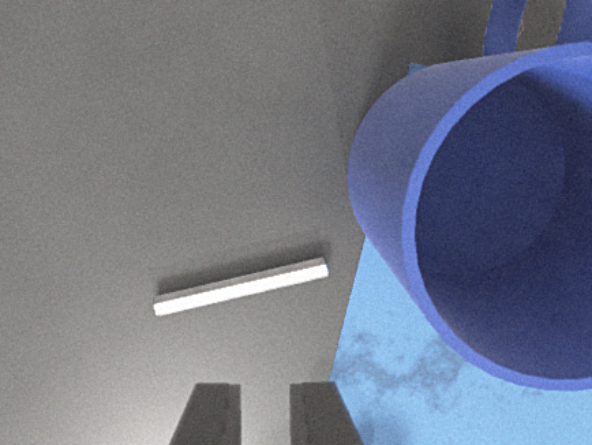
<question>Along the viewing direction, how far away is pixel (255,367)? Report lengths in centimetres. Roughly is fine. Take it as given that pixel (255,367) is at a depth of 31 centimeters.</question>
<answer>31 centimeters</answer>
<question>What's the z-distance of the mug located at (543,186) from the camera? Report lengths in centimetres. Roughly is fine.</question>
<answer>29 centimeters</answer>
